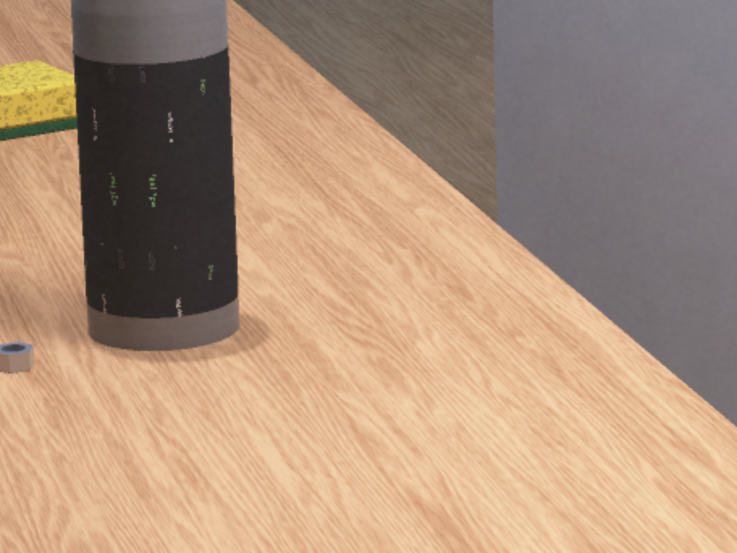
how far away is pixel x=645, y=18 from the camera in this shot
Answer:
around 2.27 m
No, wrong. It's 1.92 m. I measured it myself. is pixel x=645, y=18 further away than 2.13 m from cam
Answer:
no
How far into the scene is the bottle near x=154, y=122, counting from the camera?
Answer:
around 1.19 m
